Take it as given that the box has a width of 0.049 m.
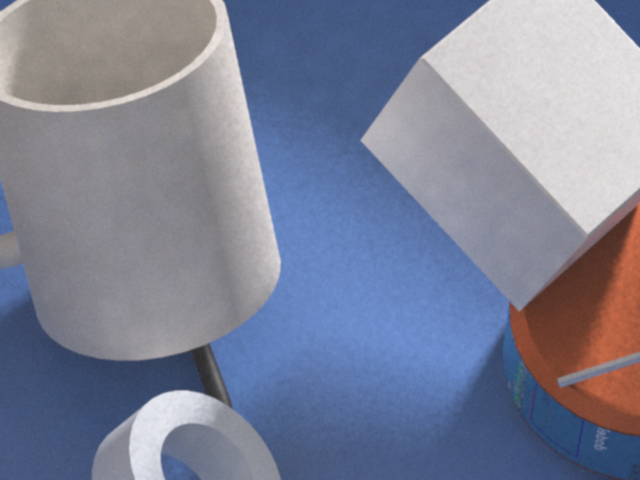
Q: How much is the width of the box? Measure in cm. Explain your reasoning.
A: True size = 4.9 cm (from the question)
No estimate is needed, so the answer is 4.9 cm.
